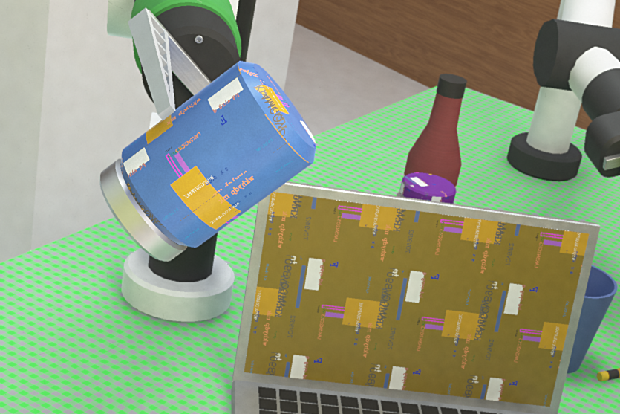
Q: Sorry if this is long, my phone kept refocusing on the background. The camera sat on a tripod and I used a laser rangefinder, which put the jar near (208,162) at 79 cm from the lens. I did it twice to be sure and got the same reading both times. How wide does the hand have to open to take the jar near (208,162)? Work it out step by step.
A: Distance = 79.0 cm (from the question)
Endpoints: (169, 115), (243, 213)
Size in pixels = √((243 − 169)² + (213 − 115)²) = 123 px
Focal length ≈ 1280 px
True size = distance × size in pixels / focal length = 79.0 × 123 / 1280 = 7.6 cm
